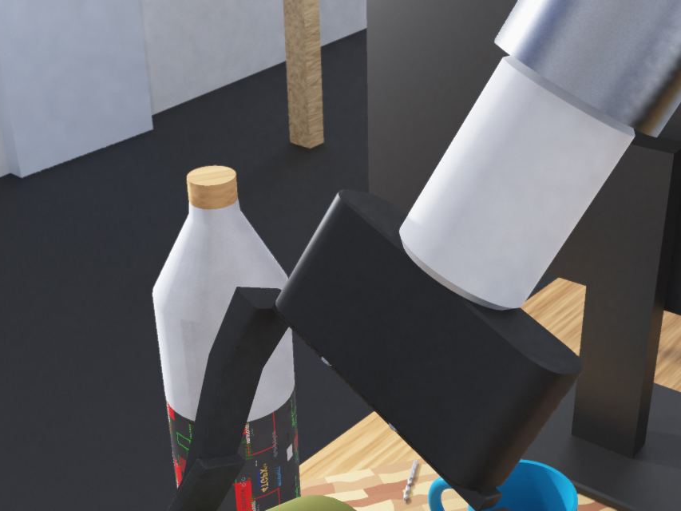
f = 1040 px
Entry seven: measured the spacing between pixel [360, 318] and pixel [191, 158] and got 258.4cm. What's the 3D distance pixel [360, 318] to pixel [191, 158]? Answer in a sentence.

No need to estimate: it's 258.4cm.

